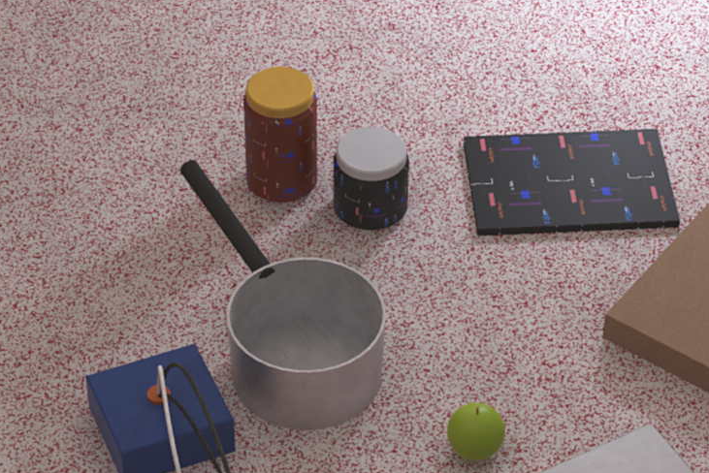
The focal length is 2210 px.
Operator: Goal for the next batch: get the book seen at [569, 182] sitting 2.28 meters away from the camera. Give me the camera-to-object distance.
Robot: approx. 2.63 meters
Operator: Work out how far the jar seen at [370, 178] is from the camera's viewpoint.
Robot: approx. 2.52 meters
